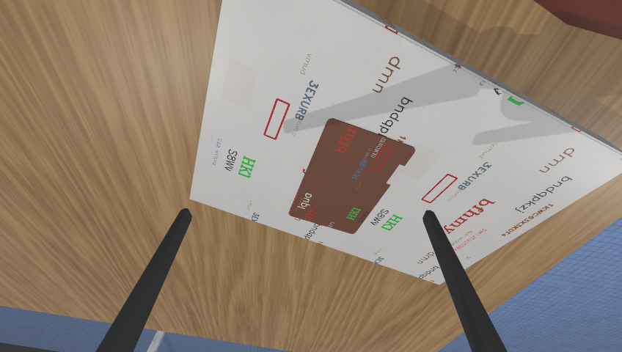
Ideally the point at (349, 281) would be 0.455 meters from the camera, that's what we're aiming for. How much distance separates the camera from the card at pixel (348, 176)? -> Approximately 0.165 meters.
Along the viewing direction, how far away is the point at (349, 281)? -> Approximately 0.298 meters.
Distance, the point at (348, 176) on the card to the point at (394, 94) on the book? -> Approximately 0.057 meters.
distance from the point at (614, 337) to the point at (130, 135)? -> Approximately 2.909 meters.
